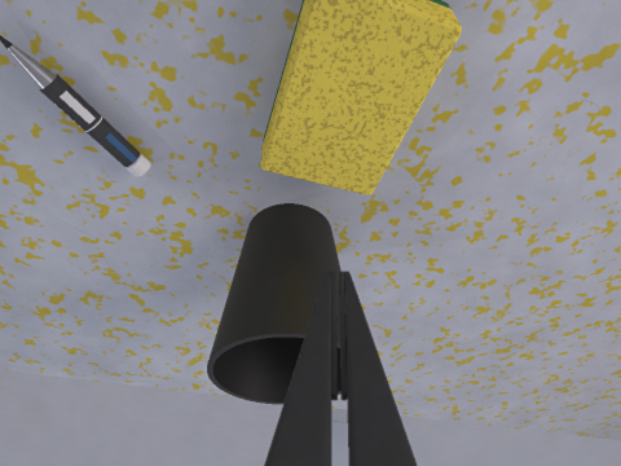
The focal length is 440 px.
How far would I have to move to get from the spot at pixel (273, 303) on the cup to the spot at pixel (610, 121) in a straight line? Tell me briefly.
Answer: Roughly 20.9 cm.
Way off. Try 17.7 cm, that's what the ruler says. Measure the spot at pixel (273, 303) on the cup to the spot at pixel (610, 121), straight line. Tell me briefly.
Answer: It's 17.7 cm.
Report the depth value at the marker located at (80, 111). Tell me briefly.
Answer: That's 18.9 cm.
